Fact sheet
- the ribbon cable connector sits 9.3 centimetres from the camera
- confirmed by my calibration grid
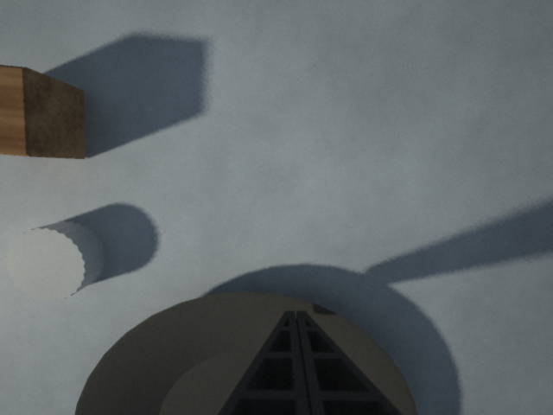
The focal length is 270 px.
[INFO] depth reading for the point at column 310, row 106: 15.5 centimetres
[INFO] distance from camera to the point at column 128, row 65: 15.1 centimetres
